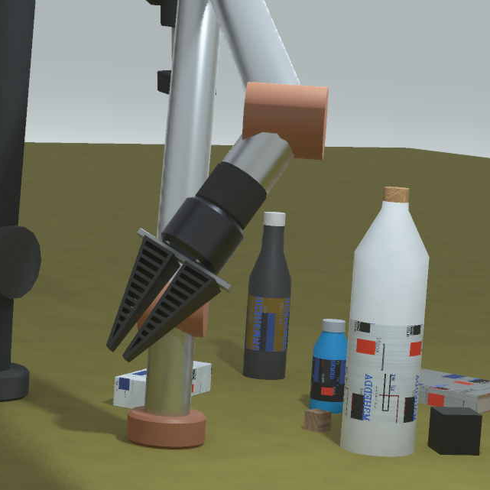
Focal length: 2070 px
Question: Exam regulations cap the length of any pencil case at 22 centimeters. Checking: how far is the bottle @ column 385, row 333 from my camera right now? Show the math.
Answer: Actual size ~ 8.7 cm
Edge pixels: (349, 318), (424, 324)
Size in pixels = sqrt((424 - 349)**2 + (324 - 318)**2) = 75 px
Distance = focal length * actual size / size in pixels = 2070 * 8.7 / 75 = 240.1 cm
